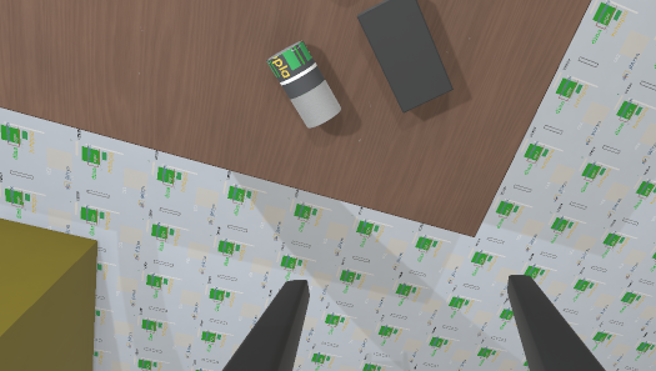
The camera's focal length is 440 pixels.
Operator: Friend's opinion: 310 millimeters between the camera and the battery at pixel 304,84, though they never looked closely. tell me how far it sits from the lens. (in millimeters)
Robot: ~357 millimeters
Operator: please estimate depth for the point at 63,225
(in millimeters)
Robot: ~1223 millimeters
